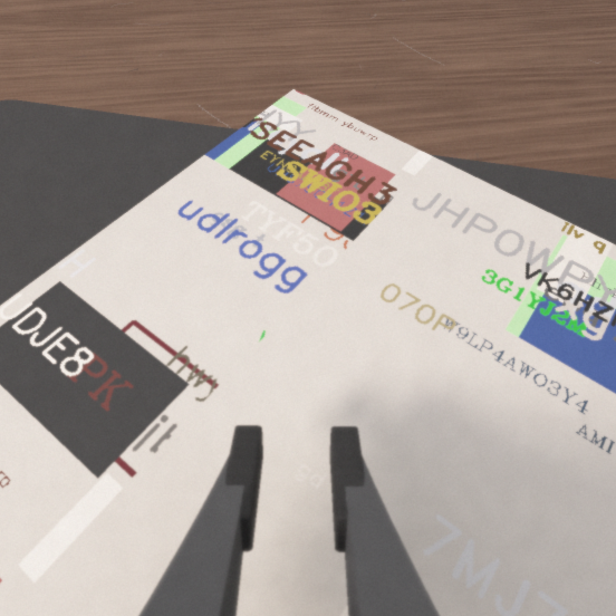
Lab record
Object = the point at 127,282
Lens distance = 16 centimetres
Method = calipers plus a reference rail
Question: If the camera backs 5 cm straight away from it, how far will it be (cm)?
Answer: It works out to 21 cm.

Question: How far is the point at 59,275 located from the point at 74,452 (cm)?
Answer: I get 6.4 cm.

